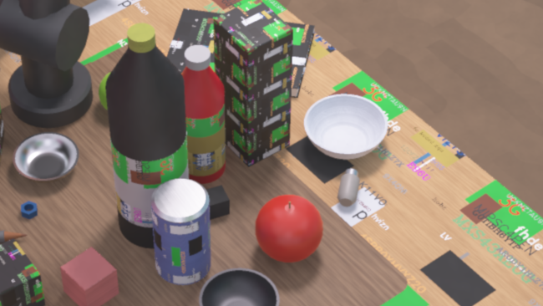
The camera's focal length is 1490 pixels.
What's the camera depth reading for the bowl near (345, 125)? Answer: The bowl near (345, 125) sits about 6 ft away.
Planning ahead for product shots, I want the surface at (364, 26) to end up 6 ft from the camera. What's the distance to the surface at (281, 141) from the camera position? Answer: The surface at (281, 141) sits about 6 ft away.
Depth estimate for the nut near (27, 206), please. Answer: Close to 6 ft.
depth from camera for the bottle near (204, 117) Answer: Estimated at 6 ft.
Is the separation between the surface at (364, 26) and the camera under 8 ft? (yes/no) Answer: no
